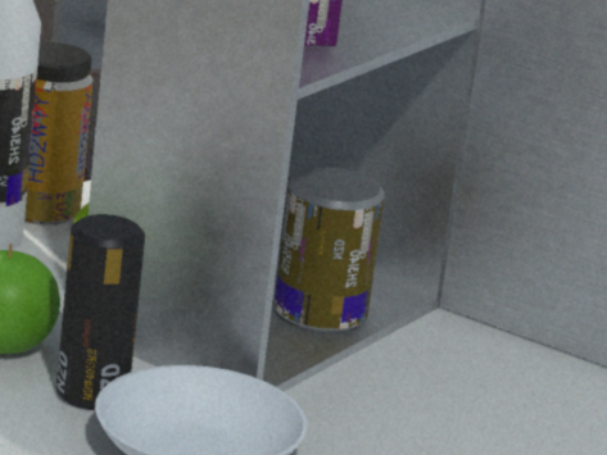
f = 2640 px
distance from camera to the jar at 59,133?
About 2.14 m
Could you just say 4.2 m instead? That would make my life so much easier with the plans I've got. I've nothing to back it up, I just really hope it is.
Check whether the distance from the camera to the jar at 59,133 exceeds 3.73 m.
No
